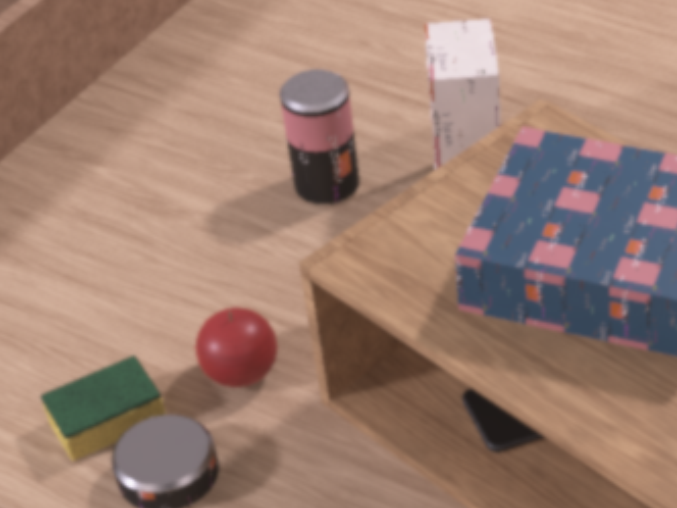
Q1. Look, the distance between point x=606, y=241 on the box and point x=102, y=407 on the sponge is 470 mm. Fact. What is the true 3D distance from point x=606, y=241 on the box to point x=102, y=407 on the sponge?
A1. 470 mm

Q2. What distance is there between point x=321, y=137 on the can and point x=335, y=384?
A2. Straight line: 277 mm.

